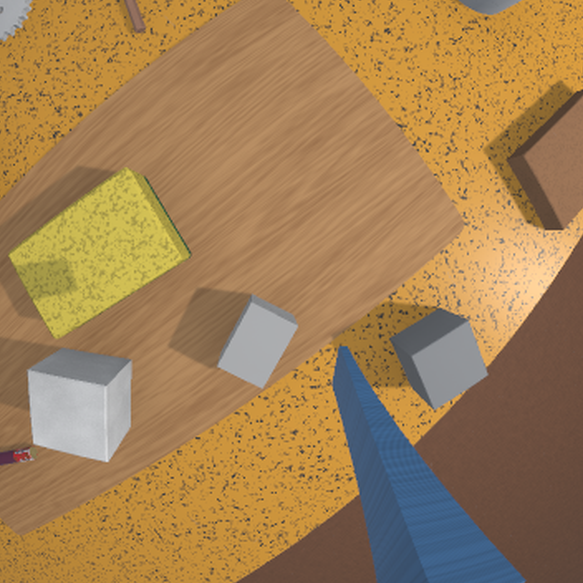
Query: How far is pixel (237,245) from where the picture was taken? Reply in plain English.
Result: I'd say 241mm.
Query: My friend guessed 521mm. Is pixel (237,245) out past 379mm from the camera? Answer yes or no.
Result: no
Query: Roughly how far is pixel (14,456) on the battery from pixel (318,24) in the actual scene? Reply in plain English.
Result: Estimated: 377mm.
